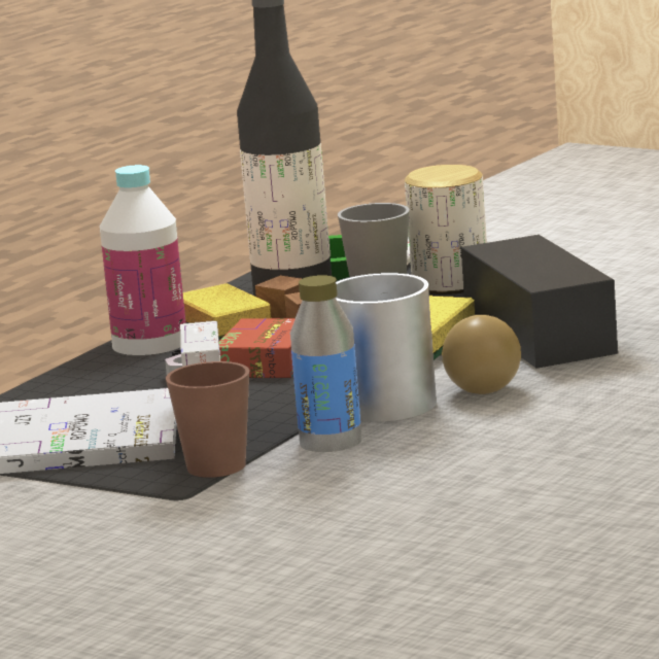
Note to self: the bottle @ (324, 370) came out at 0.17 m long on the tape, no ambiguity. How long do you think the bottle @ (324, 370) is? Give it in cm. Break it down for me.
Real size ≈ 17.0 cm (as stated)
No estimate is needed, so the answer is 17.0 cm.
